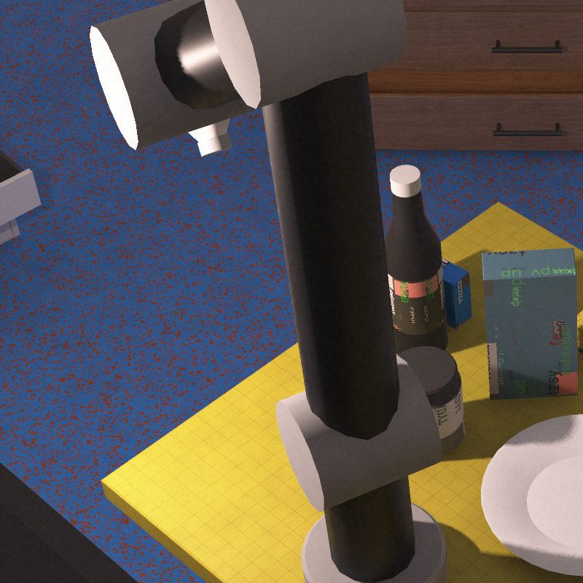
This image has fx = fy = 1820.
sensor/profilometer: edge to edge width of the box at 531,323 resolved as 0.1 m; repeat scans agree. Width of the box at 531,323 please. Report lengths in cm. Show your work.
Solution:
Actual size = 10.0 cm (as stated)
No estimate is needed, so the answer is 10.0 cm.
